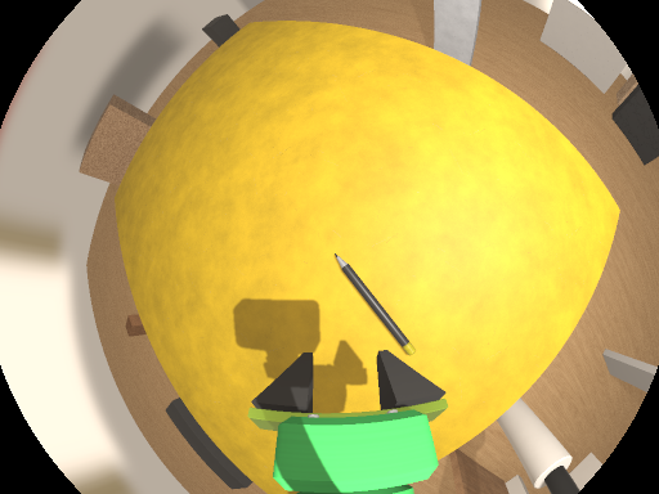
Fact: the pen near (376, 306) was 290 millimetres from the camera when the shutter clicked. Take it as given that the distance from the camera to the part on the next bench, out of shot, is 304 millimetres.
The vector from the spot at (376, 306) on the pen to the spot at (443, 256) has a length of 120 millimetres.
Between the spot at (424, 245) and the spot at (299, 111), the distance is 358 millimetres.
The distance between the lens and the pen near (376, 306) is 290 millimetres.
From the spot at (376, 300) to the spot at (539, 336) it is 293 millimetres.
